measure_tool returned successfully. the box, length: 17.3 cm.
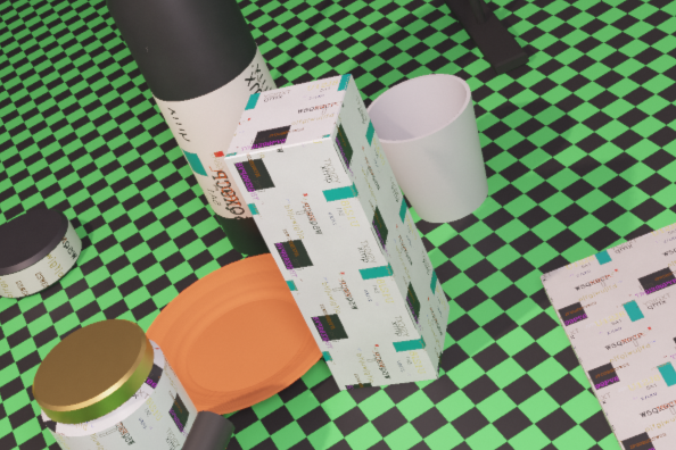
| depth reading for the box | 65.2 cm |
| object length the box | 17.3 cm |
